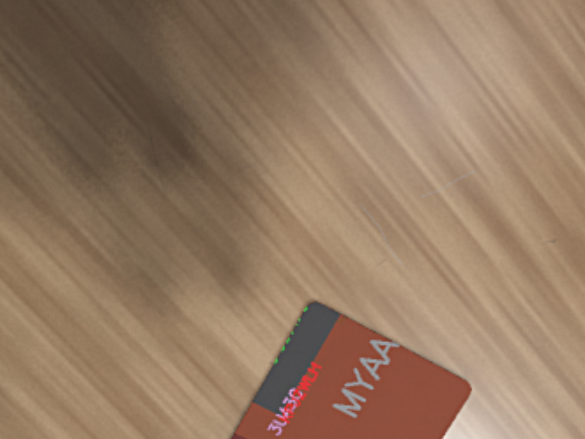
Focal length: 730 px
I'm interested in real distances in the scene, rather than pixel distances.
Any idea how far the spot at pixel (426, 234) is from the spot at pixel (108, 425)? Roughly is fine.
10 cm.
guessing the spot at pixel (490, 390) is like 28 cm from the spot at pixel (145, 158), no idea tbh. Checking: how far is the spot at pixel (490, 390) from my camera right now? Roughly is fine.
20 cm.
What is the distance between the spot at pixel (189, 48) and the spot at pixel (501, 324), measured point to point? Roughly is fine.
11 cm.
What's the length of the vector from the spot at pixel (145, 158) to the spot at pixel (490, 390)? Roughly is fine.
12 cm.
